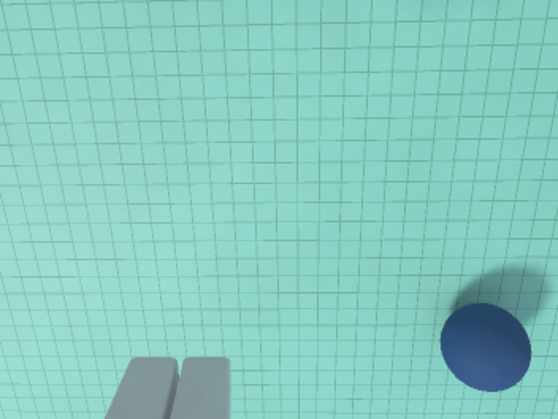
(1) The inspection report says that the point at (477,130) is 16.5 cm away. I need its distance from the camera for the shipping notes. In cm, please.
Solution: That's 16.5 cm.
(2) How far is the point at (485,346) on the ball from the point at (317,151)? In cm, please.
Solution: 8.5 cm
